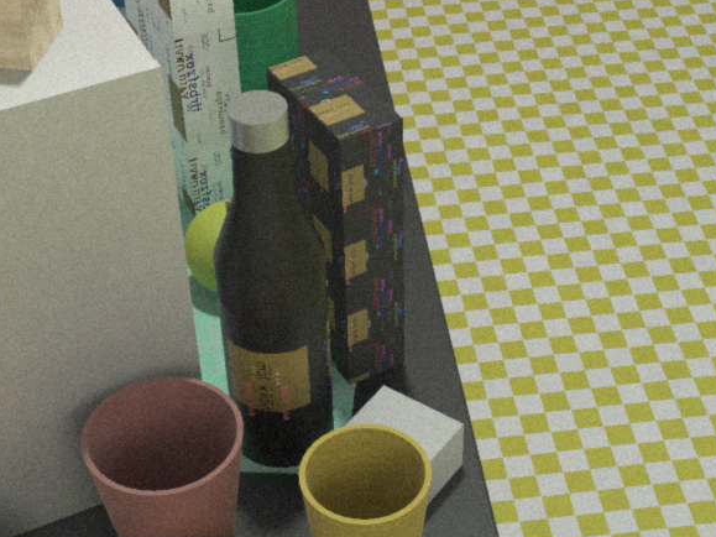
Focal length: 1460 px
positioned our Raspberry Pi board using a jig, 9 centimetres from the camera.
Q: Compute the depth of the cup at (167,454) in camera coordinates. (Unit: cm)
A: 80.2
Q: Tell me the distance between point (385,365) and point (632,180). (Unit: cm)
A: 139.3
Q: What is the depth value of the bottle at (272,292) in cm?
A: 75.7
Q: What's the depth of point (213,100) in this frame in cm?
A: 96.6
